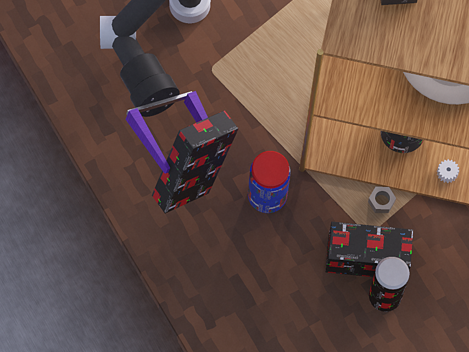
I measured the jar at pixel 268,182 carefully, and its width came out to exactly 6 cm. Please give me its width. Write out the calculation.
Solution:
Real span ≈ 6.0 cm (as stated)
So the width is 6.0 cm.
